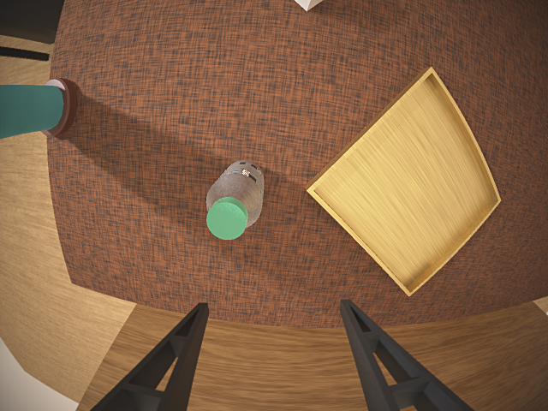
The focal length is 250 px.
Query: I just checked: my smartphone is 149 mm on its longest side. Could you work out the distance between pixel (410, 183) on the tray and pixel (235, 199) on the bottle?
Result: 247 mm.
